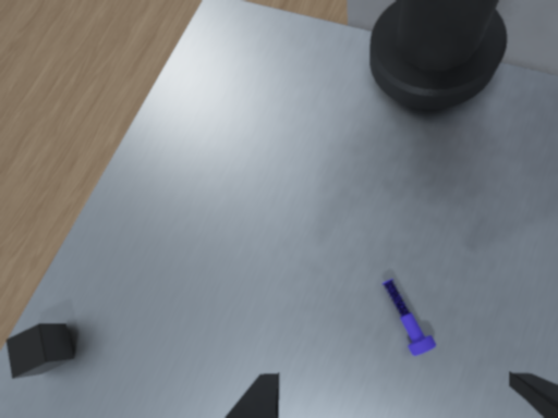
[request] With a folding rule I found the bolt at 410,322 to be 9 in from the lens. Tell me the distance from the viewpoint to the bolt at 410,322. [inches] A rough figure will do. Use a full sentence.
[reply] Relative to the camera, the bolt at 410,322 sits at a depth of 9 in.
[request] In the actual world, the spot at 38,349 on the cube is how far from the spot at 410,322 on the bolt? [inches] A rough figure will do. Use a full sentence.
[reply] The distance from the spot at 38,349 on the cube to the spot at 410,322 on the bolt is 9 in.
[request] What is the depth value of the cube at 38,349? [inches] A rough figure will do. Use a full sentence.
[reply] The depth of the cube at 38,349 is 10 in.
